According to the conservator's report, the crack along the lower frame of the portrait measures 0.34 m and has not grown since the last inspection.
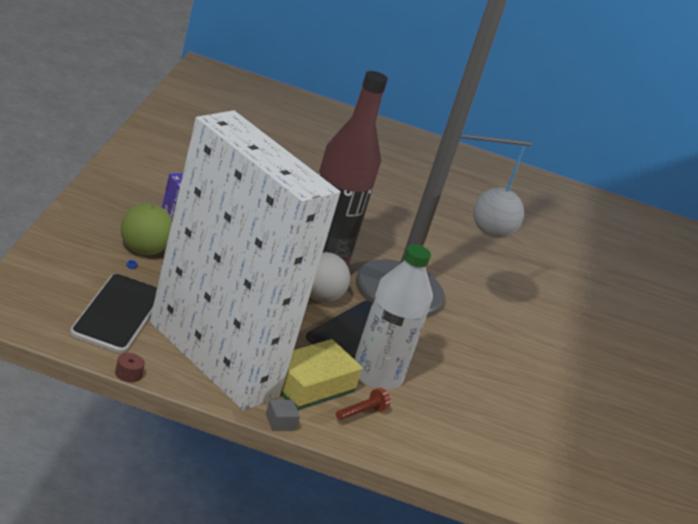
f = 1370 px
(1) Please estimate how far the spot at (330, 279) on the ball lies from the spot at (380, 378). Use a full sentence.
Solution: In the real scene, the spot at (330, 279) on the ball and the spot at (380, 378) are separated by 0.17 m, point to point.
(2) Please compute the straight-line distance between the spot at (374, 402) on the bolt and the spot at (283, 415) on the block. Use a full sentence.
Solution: Between the spot at (374, 402) on the bolt and the spot at (283, 415) on the block, the distance is 0.13 m.
